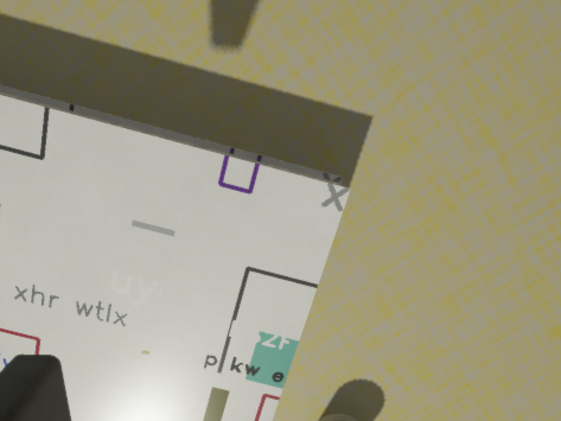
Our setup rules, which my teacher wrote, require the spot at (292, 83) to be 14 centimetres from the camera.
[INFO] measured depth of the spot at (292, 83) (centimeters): 12.5
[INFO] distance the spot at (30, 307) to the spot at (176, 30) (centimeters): 9.9
